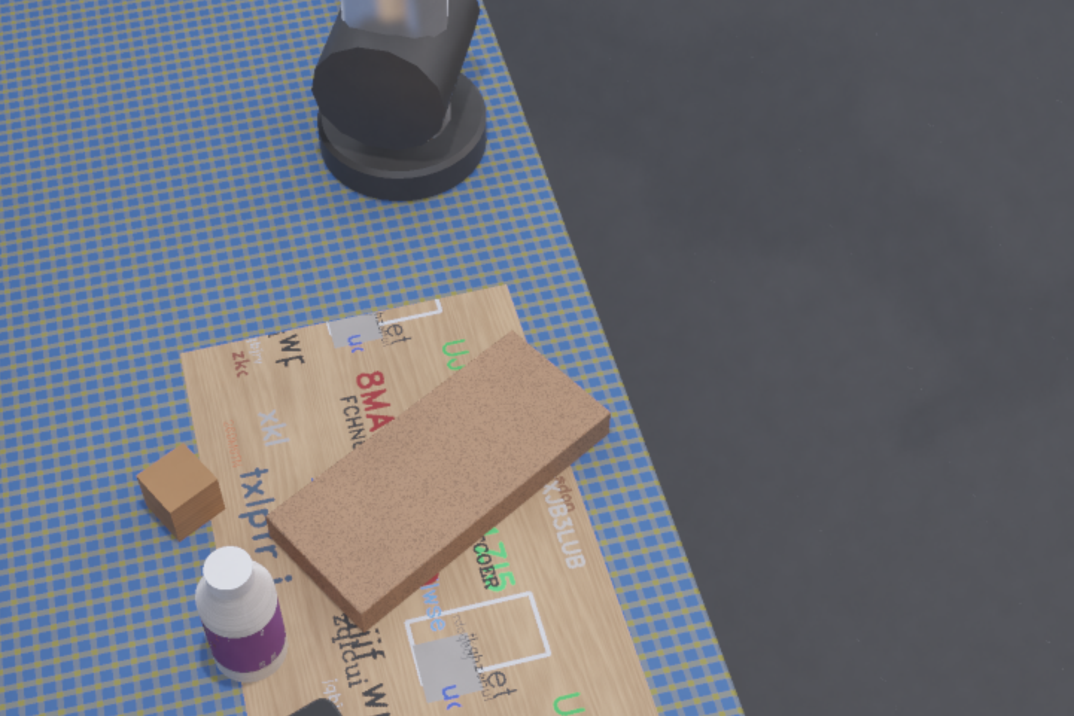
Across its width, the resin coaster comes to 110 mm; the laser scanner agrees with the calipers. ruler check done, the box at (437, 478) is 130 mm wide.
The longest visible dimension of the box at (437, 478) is 288 mm.
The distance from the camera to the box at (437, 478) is 1321 mm.
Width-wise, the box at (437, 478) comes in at 130 mm.
